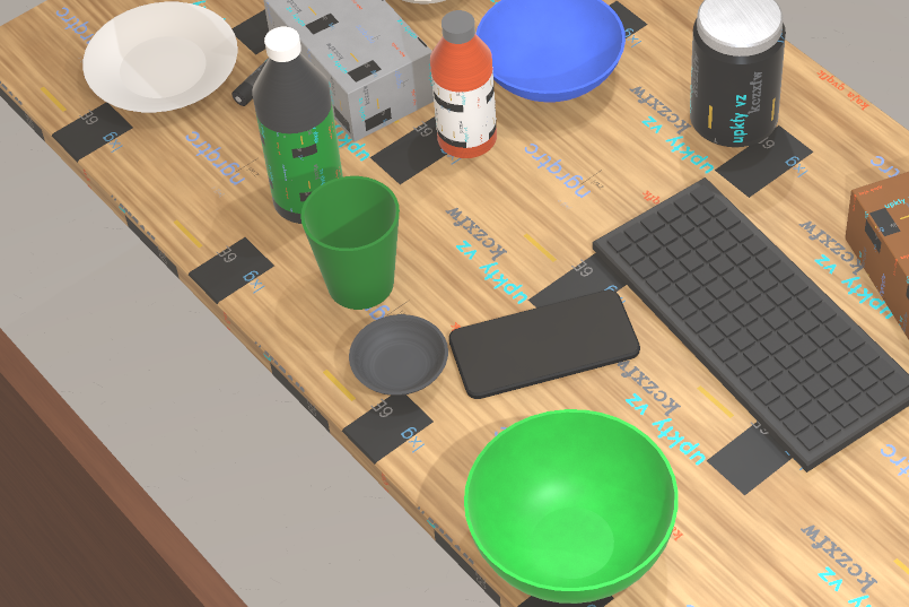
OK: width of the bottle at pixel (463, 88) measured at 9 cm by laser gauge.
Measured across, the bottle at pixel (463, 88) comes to 9 cm.
